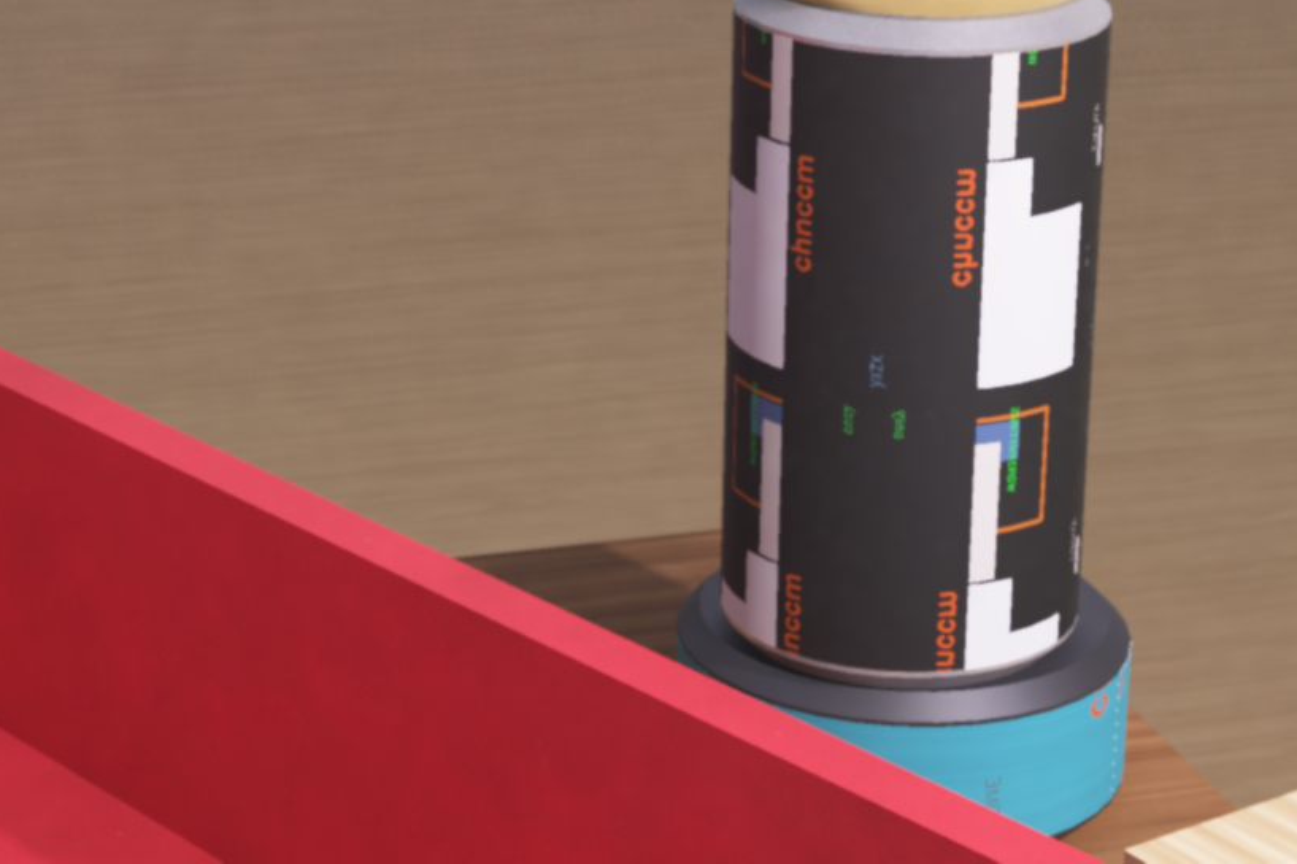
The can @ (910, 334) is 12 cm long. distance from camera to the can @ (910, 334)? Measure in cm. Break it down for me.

Real size ≈ 12.0 cm, as given
Endpoints: (906, 688), (921, 16)
Size in pixels = √((921 - 906)² + (688 - 16)²) = 672 px
Focal length ≈ 3640 px
Distance = focal length × real size / size in pixels = 3640 × 12.0 / 672 = 65.0 cm
